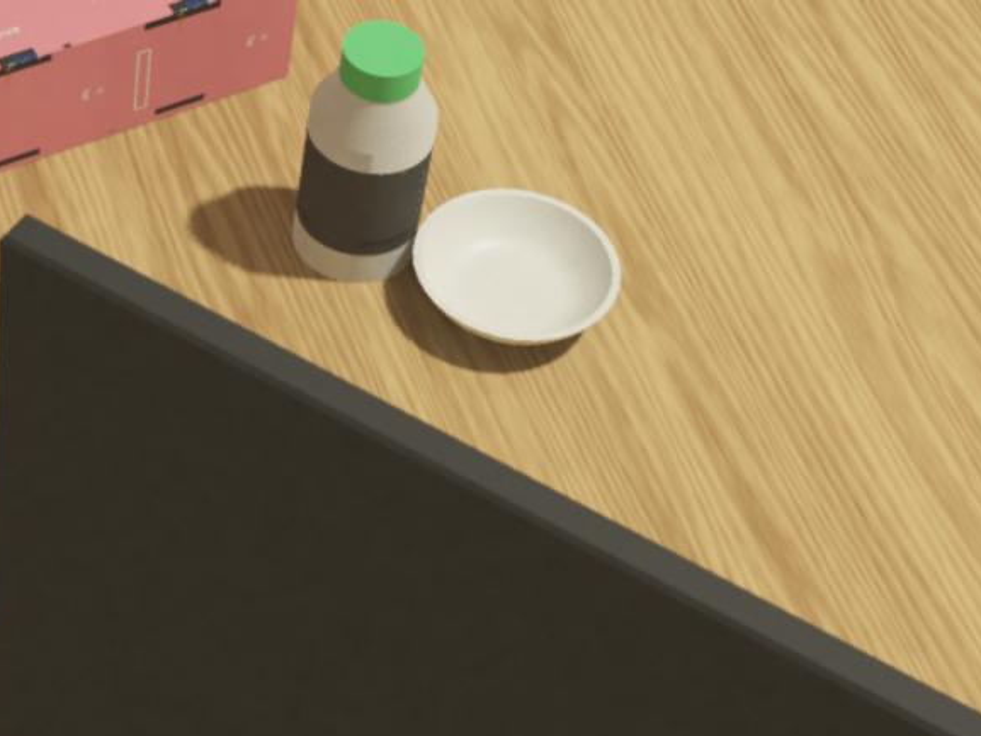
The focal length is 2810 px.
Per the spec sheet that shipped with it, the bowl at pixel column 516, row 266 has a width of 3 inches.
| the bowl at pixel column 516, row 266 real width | 3 inches |
